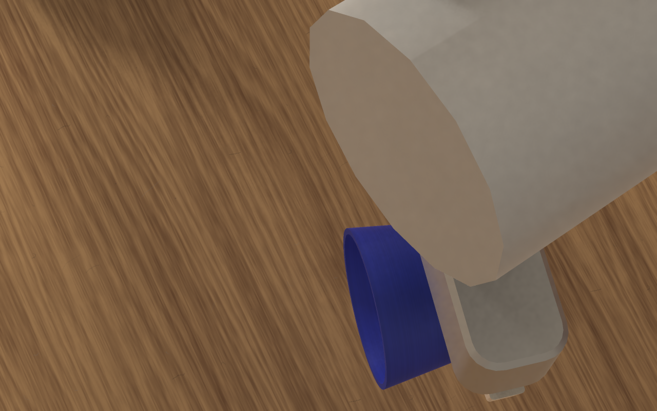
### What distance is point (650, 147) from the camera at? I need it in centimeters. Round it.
53 cm

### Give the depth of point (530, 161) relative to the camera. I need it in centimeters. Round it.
51 cm

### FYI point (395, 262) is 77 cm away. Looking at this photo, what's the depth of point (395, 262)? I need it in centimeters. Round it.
77 cm

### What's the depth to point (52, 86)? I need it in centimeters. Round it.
93 cm

